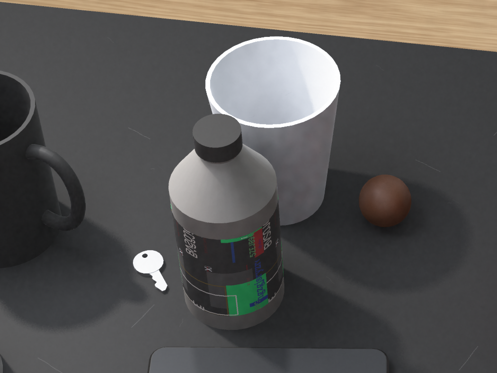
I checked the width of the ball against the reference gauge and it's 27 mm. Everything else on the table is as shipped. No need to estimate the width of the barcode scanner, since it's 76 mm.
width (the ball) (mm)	27
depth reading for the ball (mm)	759
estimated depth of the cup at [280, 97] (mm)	783
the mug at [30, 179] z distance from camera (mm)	736
